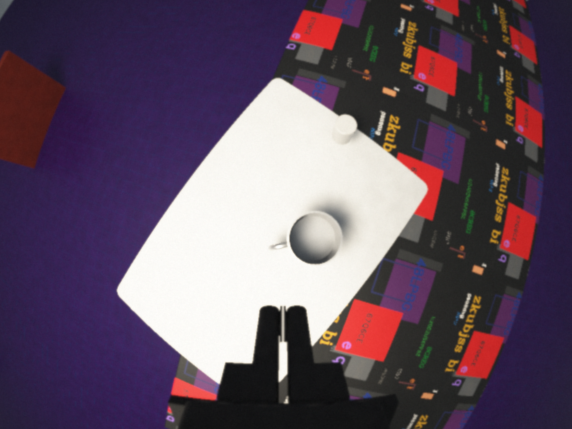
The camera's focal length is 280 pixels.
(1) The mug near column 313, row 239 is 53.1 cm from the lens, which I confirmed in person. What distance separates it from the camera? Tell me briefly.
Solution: 53.1 cm from the camera.
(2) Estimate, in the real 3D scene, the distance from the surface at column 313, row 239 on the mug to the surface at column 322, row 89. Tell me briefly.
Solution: I get 31.9 cm.
